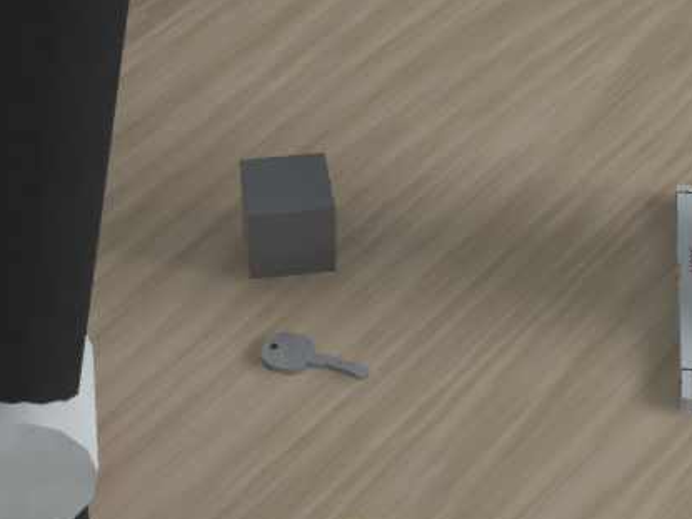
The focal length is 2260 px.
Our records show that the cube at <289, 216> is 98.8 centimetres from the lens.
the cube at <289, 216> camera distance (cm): 98.8
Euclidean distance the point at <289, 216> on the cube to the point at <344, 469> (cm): 12.4
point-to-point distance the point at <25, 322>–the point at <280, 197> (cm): 30.8
